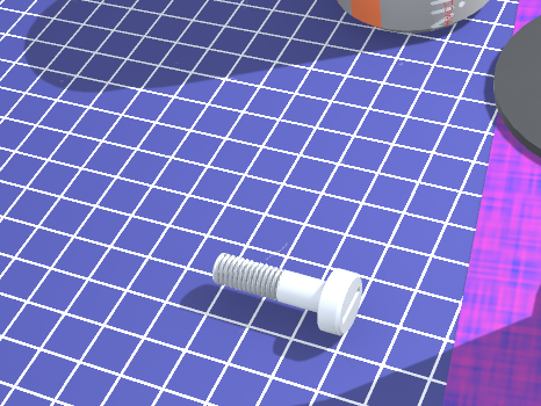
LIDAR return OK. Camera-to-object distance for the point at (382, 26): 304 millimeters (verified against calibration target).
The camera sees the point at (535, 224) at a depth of 254 millimeters.
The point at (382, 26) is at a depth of 304 millimeters.
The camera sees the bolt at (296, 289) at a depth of 238 millimeters.
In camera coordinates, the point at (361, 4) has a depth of 303 millimeters.
